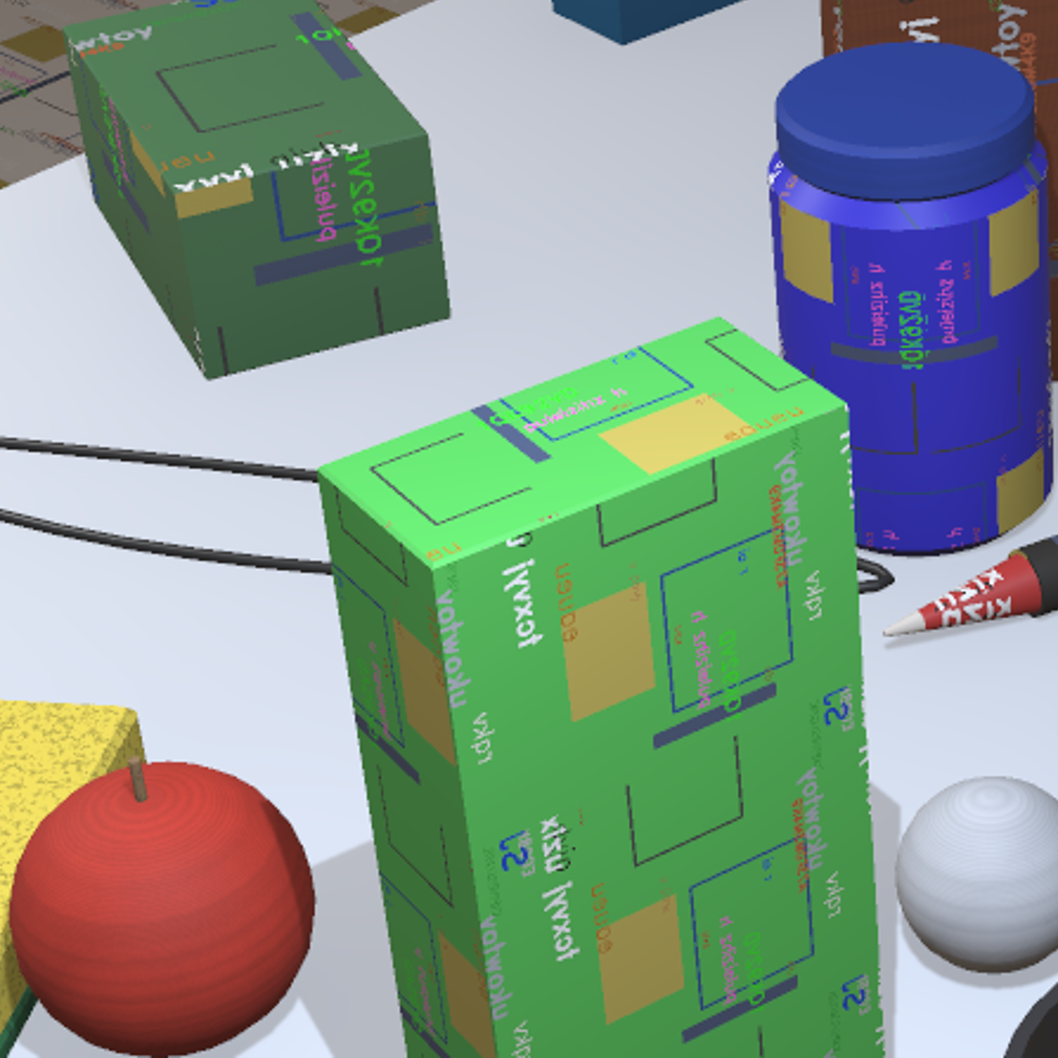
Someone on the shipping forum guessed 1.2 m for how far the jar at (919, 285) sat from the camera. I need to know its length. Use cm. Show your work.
Depth ≈ 88.1 cm
Edge pixels: (905, 43), (915, 554)
Size in the image = √((915 - 905)² + (554 - 43)²) = 511 px
Focal length ≈ 3430 px
Real size = depth · size in the image / focal length = 88.1 · 511 / 3430 = 13.1 cm
